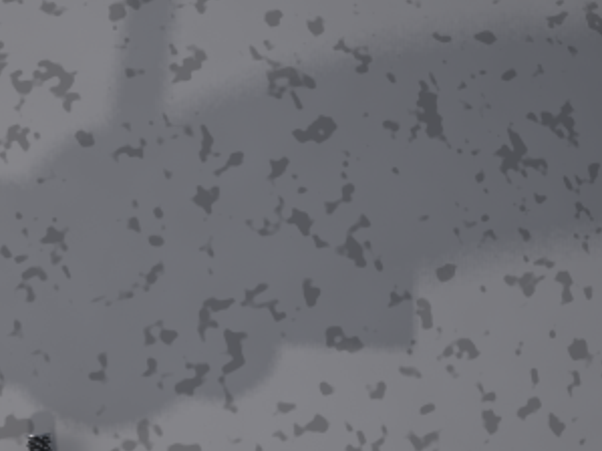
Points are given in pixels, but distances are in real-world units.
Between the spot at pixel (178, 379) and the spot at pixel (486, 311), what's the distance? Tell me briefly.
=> Estimated: 10 centimeters.
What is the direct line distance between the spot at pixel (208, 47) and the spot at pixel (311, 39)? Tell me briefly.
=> 3.5 centimeters
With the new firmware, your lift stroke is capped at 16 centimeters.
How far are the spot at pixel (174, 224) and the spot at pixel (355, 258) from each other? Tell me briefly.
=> Around 5.7 centimeters.
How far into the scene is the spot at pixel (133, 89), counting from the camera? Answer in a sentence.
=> The camera is 24.6 centimeters from the spot at pixel (133, 89).
